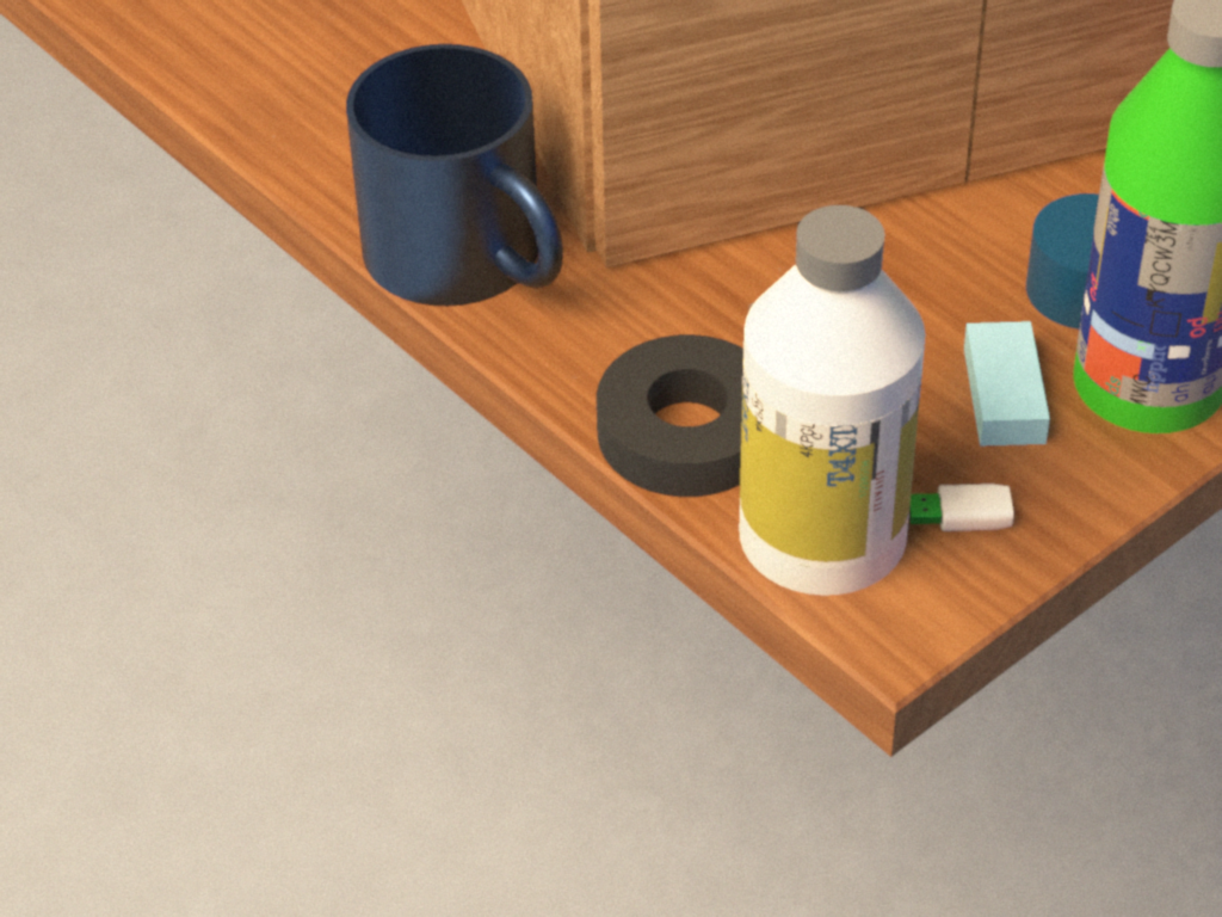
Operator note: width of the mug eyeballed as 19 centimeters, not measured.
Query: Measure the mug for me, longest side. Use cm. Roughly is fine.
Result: roughly 11 centimeters
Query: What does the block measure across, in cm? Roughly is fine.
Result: roughly 3 centimeters
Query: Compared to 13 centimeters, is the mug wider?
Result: no
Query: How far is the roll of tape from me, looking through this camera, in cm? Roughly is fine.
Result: roughly 103 centimeters
